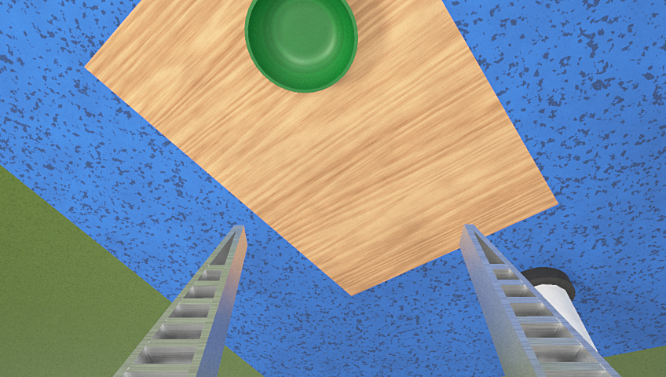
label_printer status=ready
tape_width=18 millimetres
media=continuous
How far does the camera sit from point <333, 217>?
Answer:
around 482 millimetres
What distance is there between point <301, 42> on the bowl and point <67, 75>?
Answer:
around 242 millimetres
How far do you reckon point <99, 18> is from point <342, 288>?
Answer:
around 437 millimetres
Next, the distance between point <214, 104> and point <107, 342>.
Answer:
around 2304 millimetres
